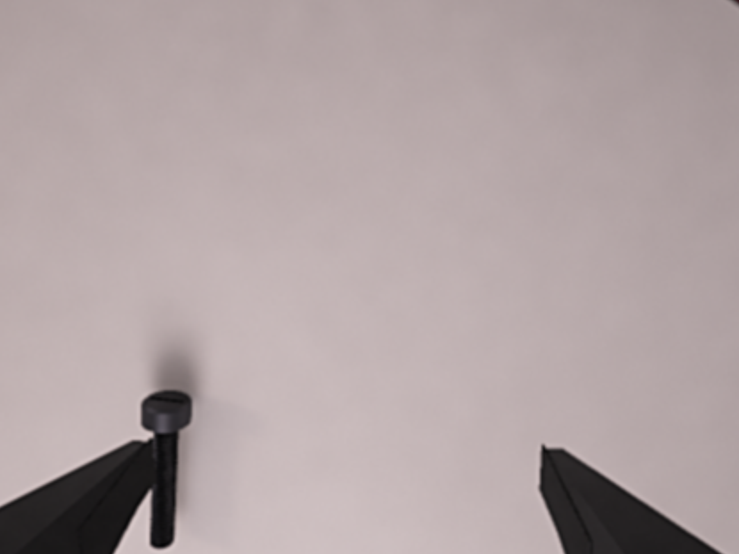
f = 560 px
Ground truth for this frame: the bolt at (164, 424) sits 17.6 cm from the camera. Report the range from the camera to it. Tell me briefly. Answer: The range from the camera to the bolt at (164, 424) is 17.6 cm.
